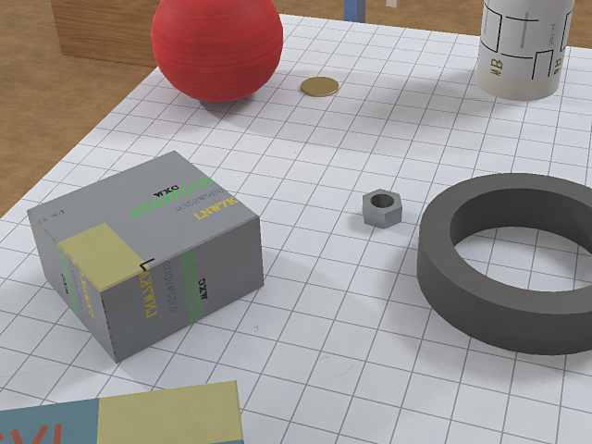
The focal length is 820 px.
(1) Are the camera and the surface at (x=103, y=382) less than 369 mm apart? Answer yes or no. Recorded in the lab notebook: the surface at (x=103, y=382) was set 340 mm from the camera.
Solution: yes
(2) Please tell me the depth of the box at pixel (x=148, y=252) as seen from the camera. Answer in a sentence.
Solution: Relative to the camera, the box at pixel (x=148, y=252) sits at a depth of 341 mm.
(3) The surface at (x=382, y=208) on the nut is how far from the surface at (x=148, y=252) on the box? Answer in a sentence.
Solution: The straight-line distance between the surface at (x=148, y=252) on the box and the surface at (x=382, y=208) on the nut is 130 mm.
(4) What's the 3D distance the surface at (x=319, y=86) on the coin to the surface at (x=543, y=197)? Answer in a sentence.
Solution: The segment joining the surface at (x=319, y=86) on the coin and the surface at (x=543, y=197) has a length of 188 mm.
